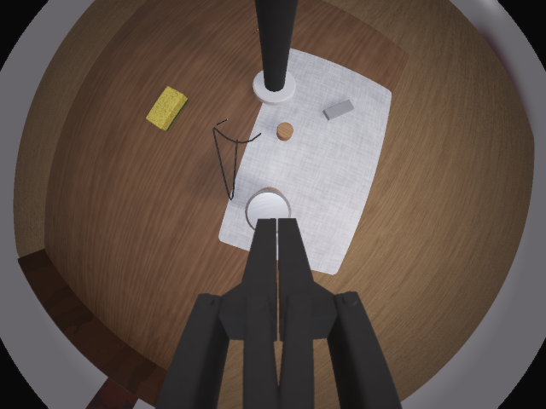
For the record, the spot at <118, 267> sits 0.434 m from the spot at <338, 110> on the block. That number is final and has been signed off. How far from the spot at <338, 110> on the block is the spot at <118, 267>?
0.434 m
